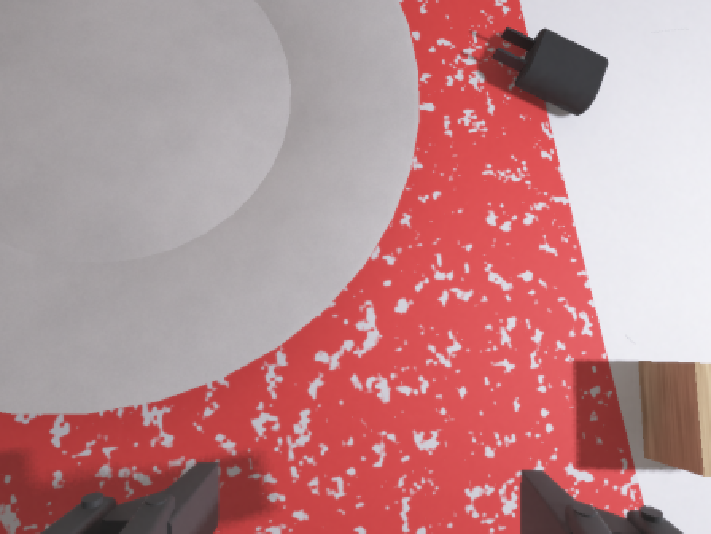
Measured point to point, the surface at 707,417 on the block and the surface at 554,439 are 6 centimetres apart.
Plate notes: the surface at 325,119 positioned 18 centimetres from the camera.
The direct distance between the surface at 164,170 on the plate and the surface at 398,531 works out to 16 centimetres.
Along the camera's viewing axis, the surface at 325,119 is 18 centimetres out.
